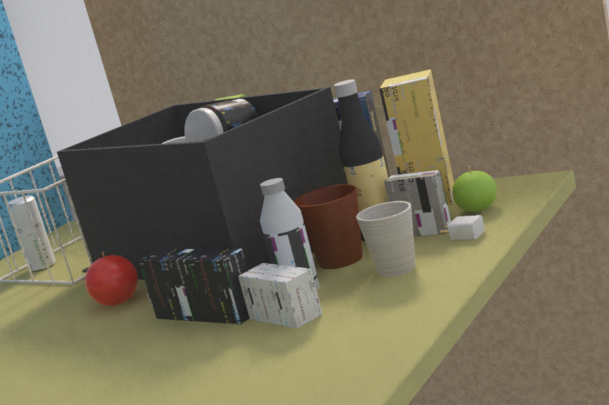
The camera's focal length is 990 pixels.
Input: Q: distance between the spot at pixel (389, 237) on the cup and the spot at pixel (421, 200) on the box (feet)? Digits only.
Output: 0.5
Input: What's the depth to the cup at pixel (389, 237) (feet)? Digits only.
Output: 4.1
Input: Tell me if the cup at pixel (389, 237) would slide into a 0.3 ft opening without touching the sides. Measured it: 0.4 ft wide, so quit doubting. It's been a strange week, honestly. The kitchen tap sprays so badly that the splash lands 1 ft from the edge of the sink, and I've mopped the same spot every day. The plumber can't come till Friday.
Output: no
